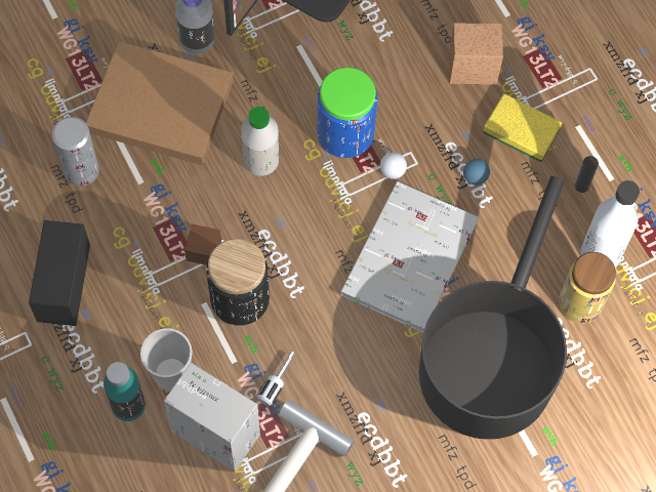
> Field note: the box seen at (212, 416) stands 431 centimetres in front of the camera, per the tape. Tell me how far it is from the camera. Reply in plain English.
Based on your figure, 431 centimetres.
